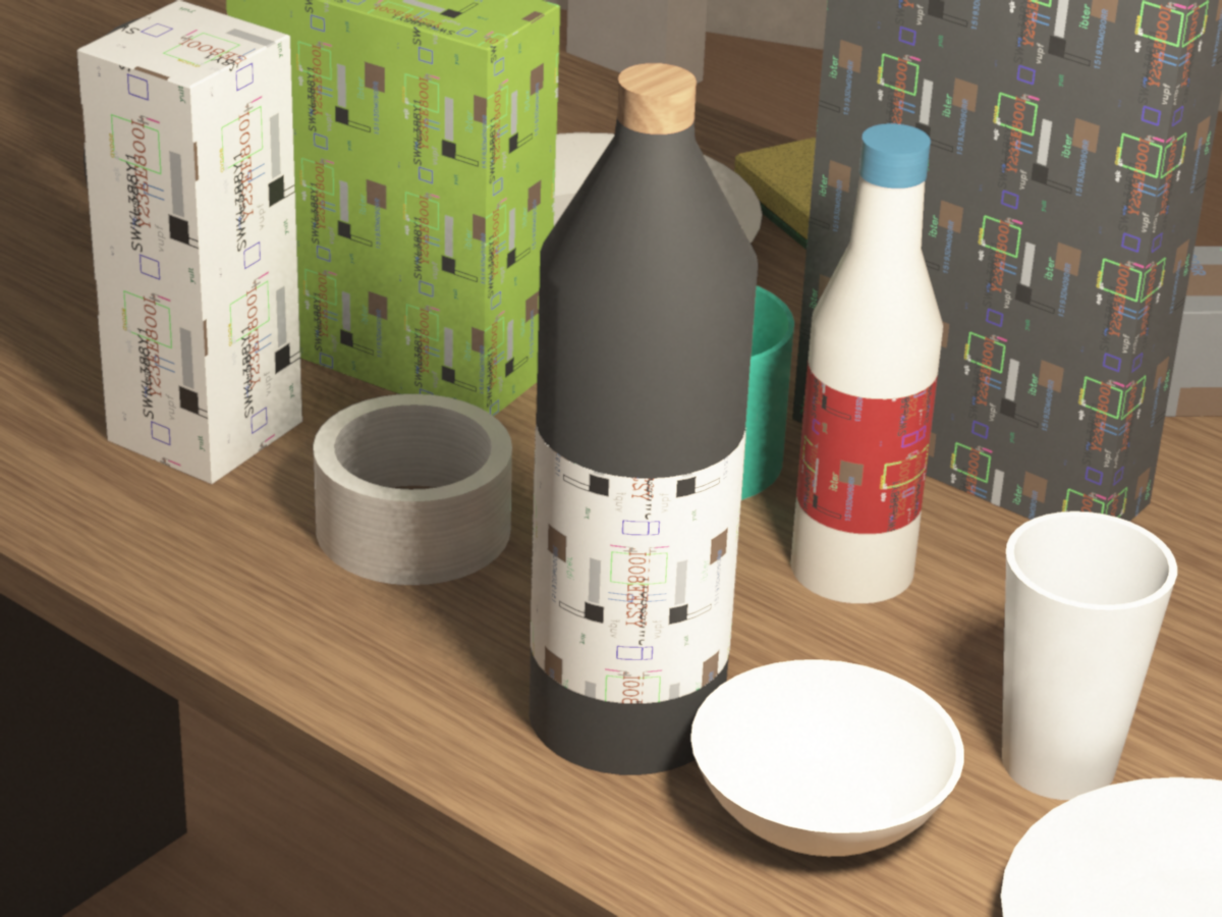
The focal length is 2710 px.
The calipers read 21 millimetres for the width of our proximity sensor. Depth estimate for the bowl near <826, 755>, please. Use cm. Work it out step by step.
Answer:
Actual size ≈ 11.2 cm
Edge pixels: (697, 758), (962, 758)
Size in pixels = 962 - 697 = 265 px
Depth = focal length · actual size / size in pixels = 2710 · 11.2 / 265 = 114.5 cm
